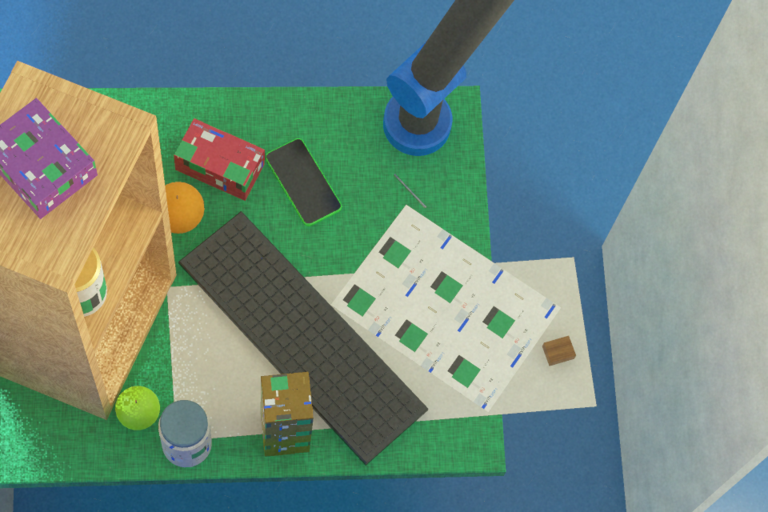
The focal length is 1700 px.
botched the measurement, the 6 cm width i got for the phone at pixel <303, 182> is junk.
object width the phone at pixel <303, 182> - 7 cm
